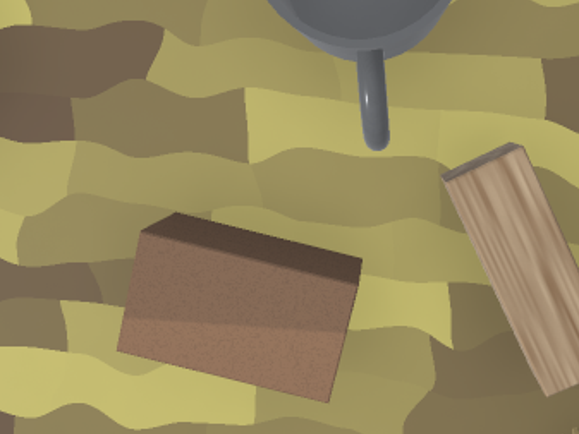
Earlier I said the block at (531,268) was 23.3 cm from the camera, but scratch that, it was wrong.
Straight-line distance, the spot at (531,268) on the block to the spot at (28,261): 23.1 cm.
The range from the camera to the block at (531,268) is 30.1 cm.
